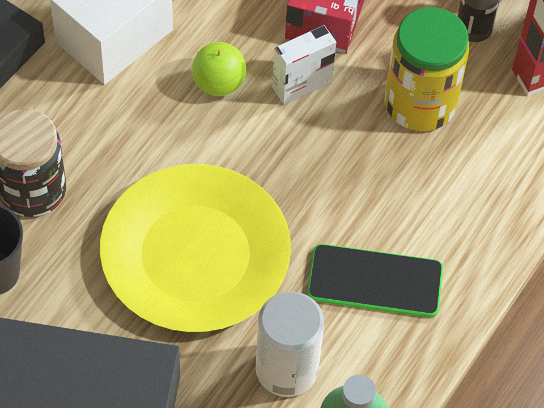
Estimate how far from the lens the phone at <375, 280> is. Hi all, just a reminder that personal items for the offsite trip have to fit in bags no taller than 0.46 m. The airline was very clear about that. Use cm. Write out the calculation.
Physical size ≈ 14.2 cm
Edge pixels: (310, 271), (440, 289)
Size in the image = √((440 - 310)² + (289 - 271)²) = 131 px
Focal length ≈ 1810 px
Distance = focal length · physical size / size in the image = 1810 · 14.2 / 131 = 196.2 cm
